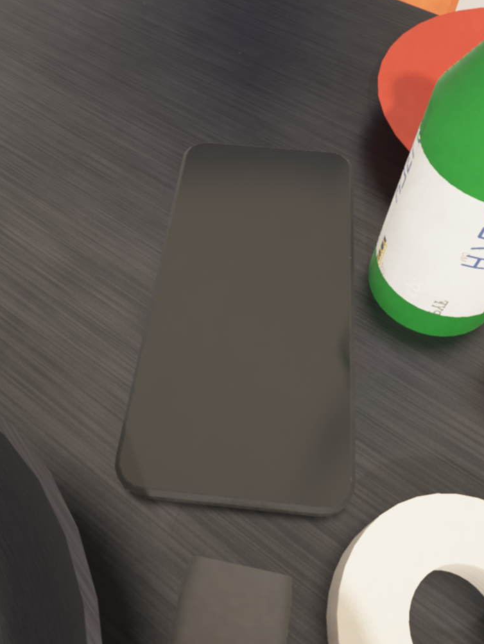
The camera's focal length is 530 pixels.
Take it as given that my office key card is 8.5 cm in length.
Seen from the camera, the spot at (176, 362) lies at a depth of 18.7 cm.
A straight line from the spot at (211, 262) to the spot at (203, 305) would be 2 cm long.
